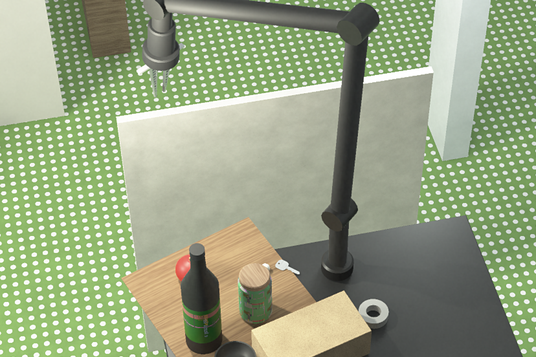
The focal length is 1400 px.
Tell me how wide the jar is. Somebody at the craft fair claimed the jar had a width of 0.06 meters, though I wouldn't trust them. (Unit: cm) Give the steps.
Distance ≈ 287.0 cm
Edge pixels: (238, 293), (271, 292)
Size in the image = √((271 − 238)² + (293 − 292)²) = 33 px
Real size = distance × size in the image ÷ focal length = 287.0 × 33 ÷ 1400 = 6.8 cm
